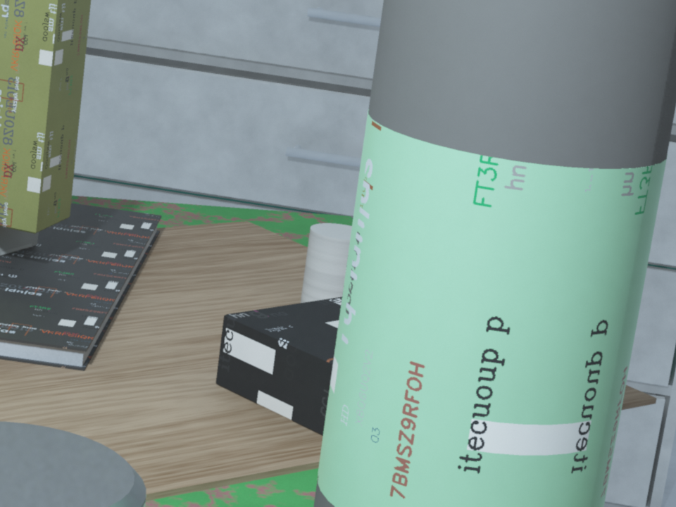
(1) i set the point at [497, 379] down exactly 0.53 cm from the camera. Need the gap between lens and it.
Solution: It looks closer to 0.53 metres, so I'd double-check that 0.53 cm.
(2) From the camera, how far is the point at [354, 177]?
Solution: The point at [354, 177] sits about 2.283 metres away.
